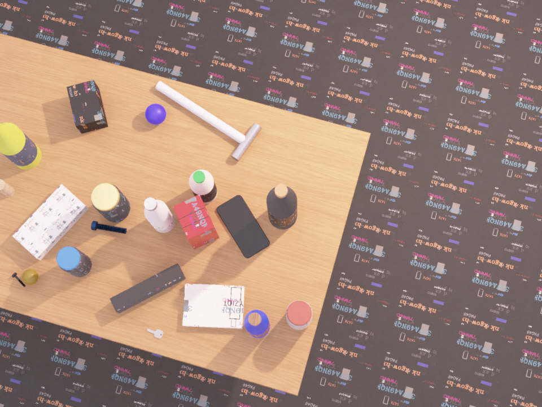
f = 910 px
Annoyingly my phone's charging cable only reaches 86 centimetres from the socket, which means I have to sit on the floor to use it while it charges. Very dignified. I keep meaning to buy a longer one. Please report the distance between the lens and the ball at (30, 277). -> 236 centimetres.
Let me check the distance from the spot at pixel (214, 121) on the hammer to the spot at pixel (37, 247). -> 57 centimetres.
